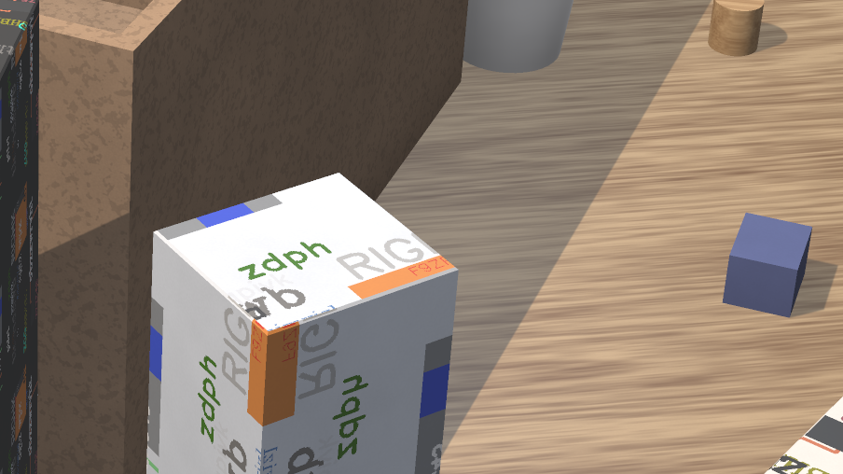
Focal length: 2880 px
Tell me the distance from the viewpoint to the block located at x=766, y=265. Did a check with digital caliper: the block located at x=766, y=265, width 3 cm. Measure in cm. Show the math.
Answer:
True size: about 3.0 cm (from the question)
Opposite edges: (729, 256), (804, 272)
Apparent size = sqrt((804 - 729)^2 + (272 - 256)^2) = 77 px
Distance = focal length * true size / apparent size = 2880 * 3.0 / 77 = 112.2 cm
